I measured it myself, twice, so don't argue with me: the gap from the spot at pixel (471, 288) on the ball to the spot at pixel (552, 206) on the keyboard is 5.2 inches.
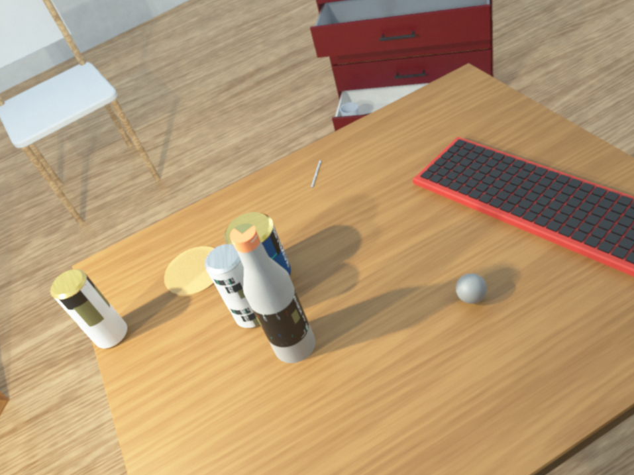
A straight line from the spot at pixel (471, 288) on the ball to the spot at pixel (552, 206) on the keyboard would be 5.2 inches long.
